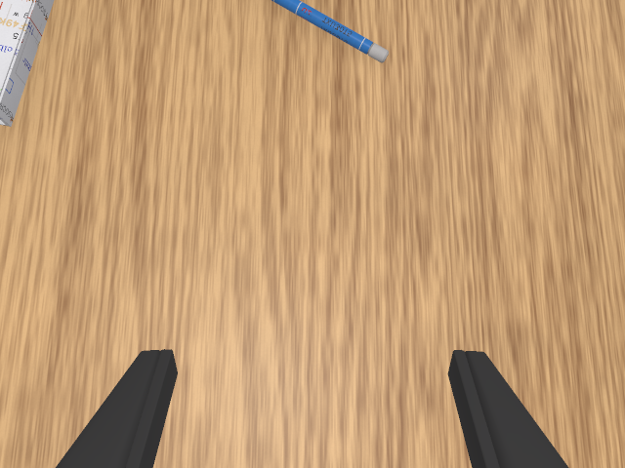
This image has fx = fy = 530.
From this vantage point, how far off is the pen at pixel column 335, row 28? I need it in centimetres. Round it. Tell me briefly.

Estimated at 29 cm.

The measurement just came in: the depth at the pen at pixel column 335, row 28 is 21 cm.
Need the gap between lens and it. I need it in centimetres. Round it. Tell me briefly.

The depth is 21 cm.

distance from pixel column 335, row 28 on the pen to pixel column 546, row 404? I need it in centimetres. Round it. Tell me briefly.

16 cm

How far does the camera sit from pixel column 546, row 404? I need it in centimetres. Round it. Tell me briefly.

Depth: 19 cm.

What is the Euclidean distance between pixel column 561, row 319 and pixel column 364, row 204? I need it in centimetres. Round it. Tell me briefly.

9 cm

